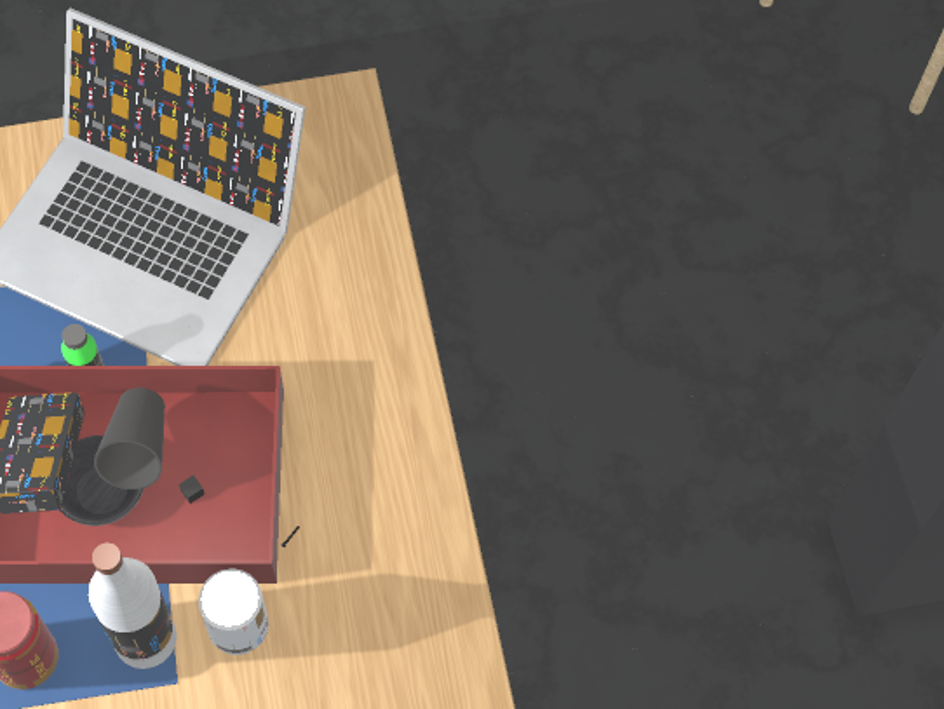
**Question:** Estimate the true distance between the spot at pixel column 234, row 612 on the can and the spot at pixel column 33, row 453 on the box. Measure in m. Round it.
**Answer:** Roughly 0.3m.

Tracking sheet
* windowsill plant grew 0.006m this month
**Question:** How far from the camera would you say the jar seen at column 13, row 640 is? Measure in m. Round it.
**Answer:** Roughly 2m.

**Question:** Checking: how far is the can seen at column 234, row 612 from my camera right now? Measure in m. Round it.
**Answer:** Roughly 2m.

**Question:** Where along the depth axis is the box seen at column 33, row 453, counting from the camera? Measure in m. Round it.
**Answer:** Roughly 2.2m.

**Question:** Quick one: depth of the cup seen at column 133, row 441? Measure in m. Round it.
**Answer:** Roughly 2.1m.

